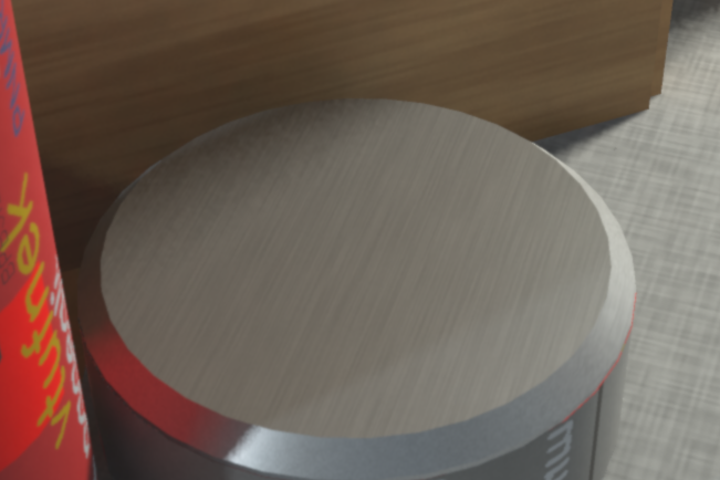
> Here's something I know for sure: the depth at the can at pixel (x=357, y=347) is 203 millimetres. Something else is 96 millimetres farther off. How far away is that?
299 millimetres
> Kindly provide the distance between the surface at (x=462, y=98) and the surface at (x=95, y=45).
64 millimetres
